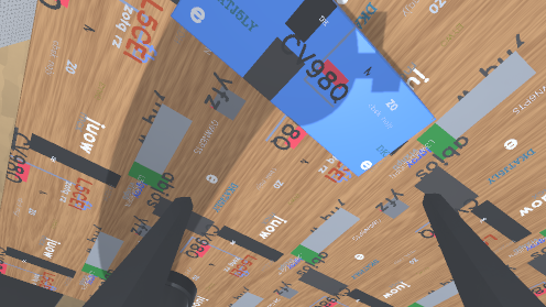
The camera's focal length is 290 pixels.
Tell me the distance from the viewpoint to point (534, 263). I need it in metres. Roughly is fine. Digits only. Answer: 0.36
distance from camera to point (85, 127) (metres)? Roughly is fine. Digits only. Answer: 0.31
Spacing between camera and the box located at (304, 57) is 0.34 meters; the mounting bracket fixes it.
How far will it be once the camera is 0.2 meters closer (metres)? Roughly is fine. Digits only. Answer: 0.14
